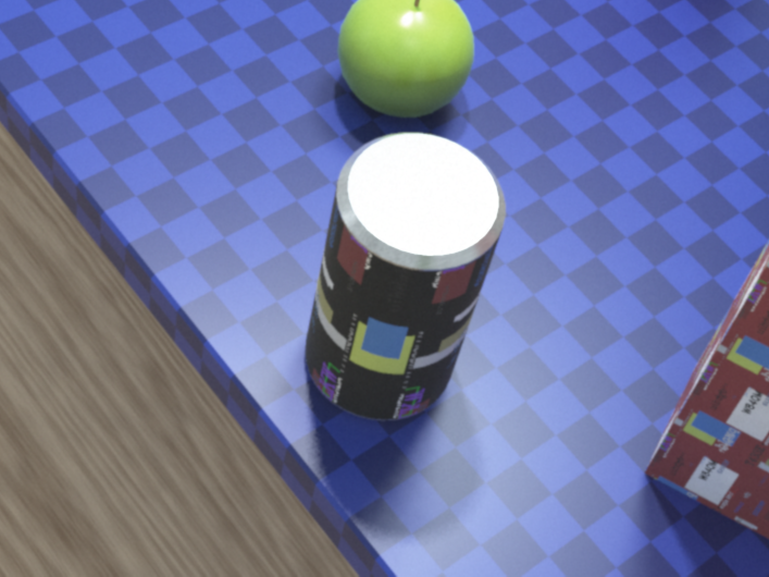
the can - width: 64 mm
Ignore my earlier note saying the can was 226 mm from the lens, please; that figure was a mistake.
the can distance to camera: 588 mm
